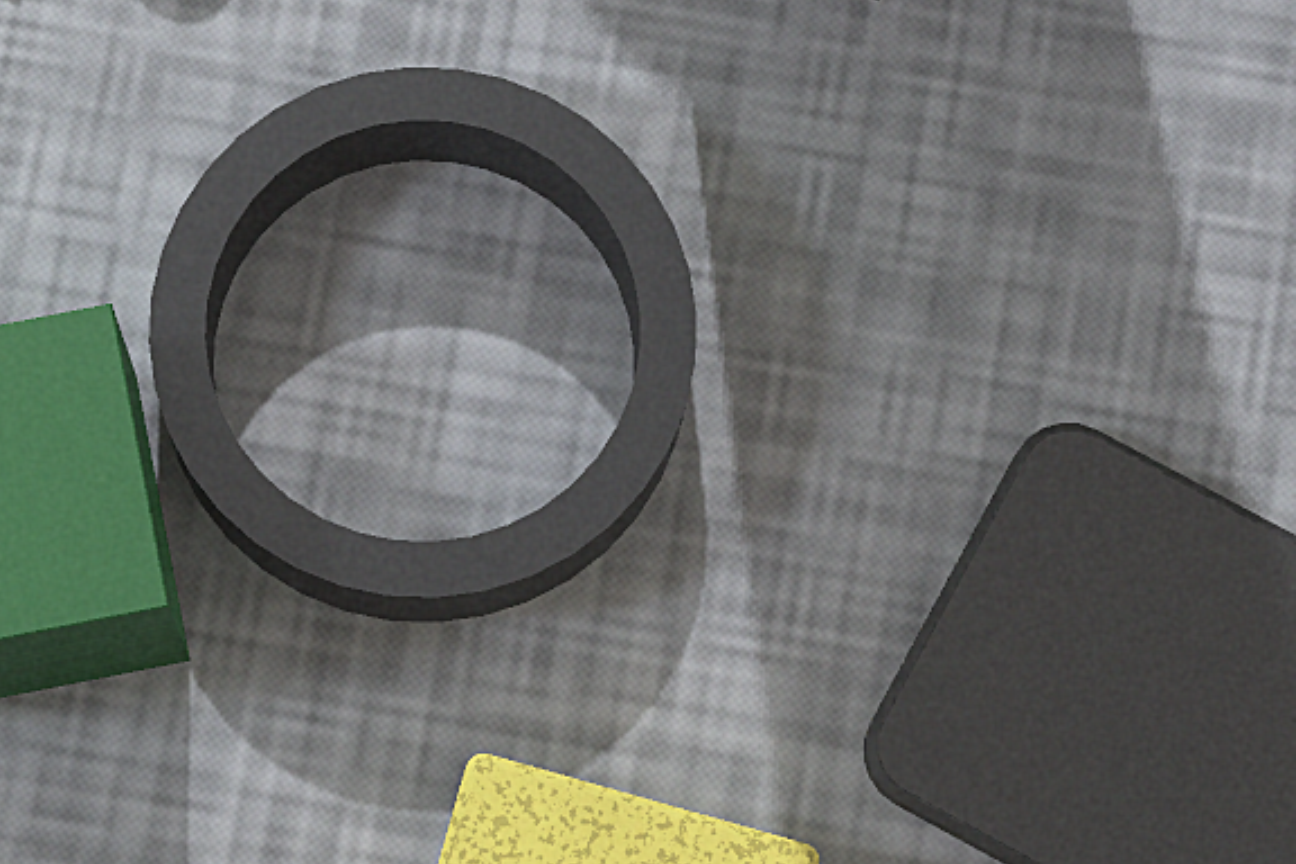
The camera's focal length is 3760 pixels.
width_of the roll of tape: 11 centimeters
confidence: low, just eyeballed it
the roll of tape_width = 9.5 centimeters.
